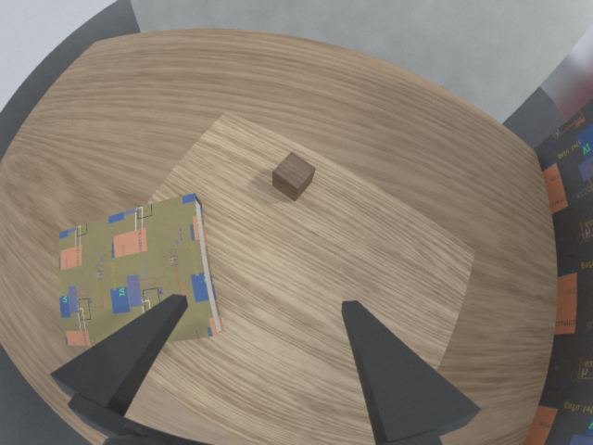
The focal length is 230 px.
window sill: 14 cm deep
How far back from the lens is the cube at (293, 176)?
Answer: 20.7 cm
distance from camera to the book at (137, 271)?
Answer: 16.9 cm
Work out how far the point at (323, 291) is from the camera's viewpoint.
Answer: 20.5 cm
